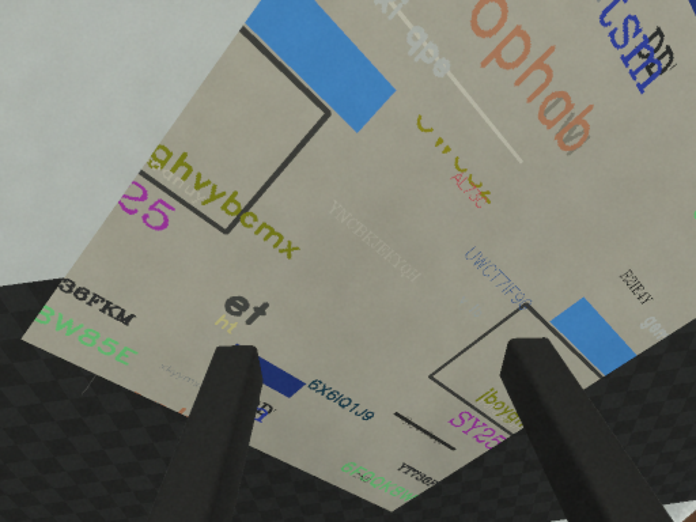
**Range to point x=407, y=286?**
Maybe 15 cm.

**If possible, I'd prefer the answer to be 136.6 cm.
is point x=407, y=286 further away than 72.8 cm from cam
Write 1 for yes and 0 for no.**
0

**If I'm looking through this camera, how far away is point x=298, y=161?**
That's 12.3 cm.

